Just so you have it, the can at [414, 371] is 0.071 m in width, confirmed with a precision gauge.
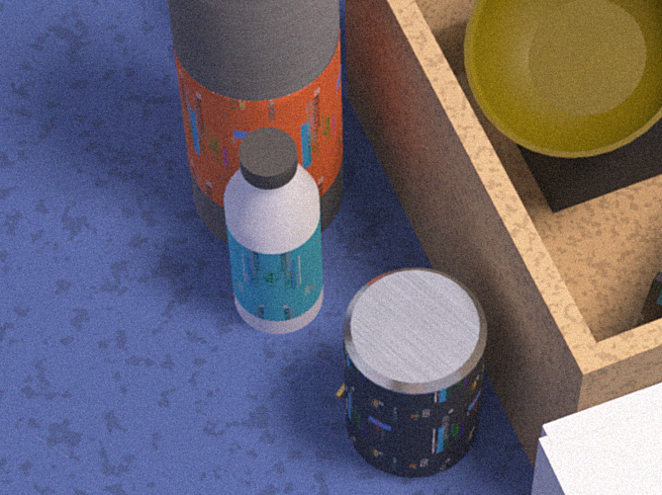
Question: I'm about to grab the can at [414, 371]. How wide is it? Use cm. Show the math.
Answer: True size = 7.1 cm, as given
Answer: 7.1 cm
